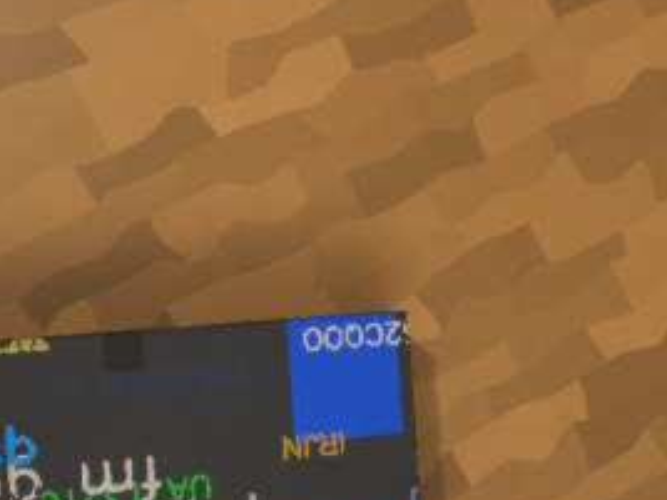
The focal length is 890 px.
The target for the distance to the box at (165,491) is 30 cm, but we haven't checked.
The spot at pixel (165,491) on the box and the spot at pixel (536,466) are 15.5 cm apart.
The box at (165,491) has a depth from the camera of 30.7 cm.
